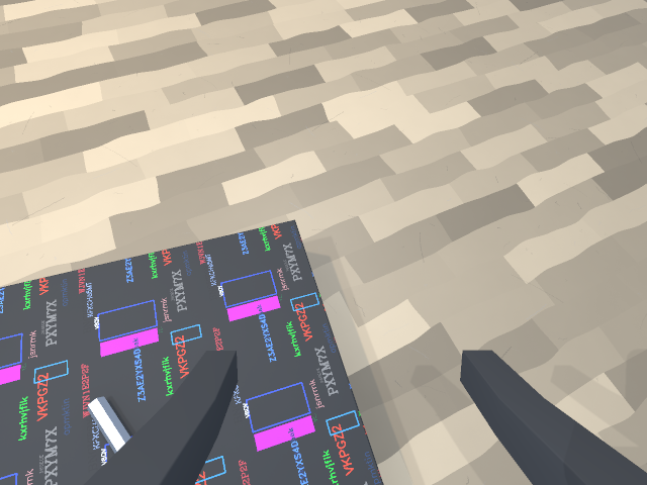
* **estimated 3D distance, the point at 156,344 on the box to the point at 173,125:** 219 millimeters.
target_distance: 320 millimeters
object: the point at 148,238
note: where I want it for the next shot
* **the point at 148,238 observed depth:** 305 millimeters.
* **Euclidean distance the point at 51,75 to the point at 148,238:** 219 millimeters.
